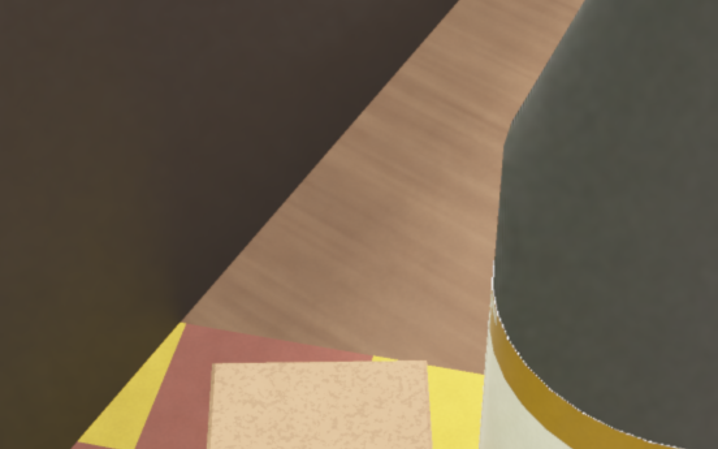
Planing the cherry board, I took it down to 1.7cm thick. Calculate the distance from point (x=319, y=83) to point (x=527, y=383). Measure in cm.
19.5cm.
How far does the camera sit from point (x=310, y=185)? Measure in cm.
41.4cm.
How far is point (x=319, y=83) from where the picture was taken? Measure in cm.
40.2cm.
